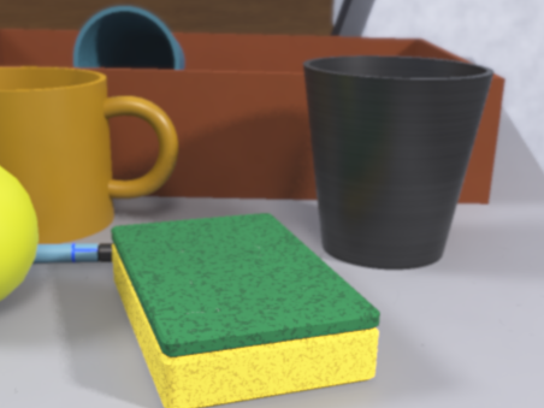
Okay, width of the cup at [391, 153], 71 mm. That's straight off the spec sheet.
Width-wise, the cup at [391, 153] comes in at 71 mm.
